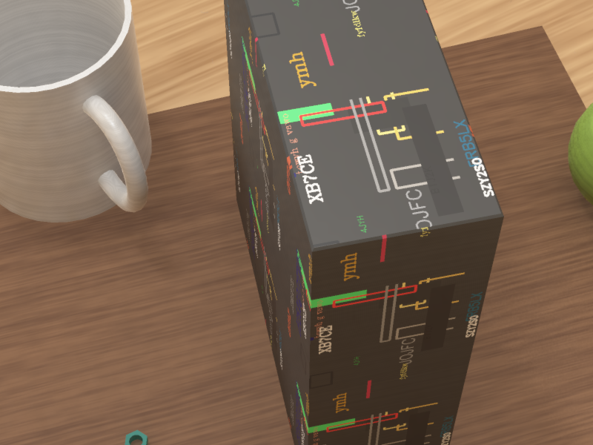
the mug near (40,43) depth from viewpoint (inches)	26.7
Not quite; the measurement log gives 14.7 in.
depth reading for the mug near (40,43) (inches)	14.7
